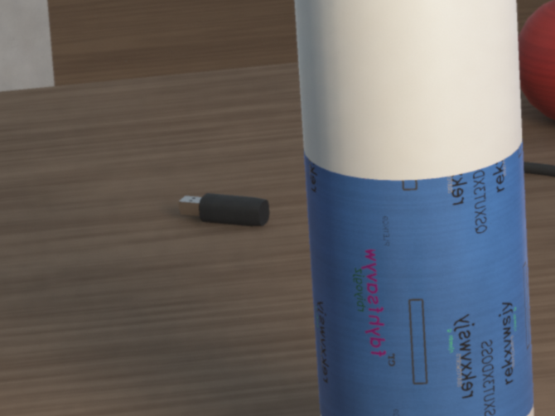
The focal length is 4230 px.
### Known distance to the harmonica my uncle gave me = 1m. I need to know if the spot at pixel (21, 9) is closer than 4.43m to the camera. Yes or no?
yes

